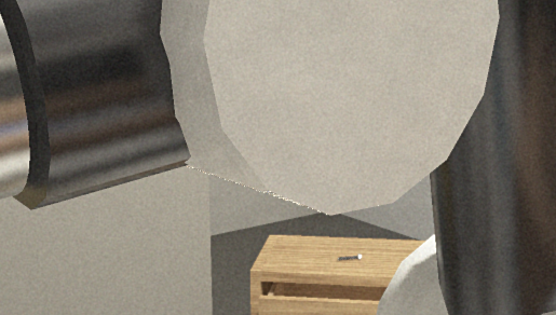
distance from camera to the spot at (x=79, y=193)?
24 cm
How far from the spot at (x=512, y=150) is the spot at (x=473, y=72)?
9.4 cm
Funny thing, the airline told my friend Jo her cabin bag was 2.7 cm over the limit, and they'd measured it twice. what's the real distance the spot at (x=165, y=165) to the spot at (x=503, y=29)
13.9 cm
